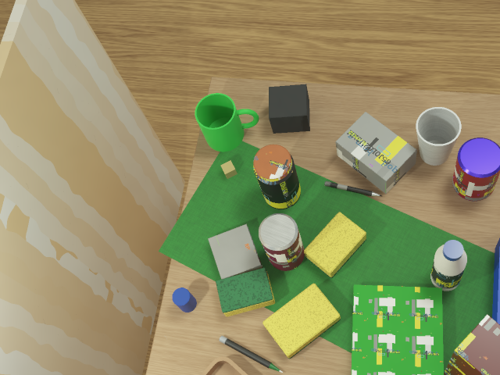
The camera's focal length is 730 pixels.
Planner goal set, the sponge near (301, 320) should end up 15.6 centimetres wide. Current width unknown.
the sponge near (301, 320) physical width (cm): 7.7
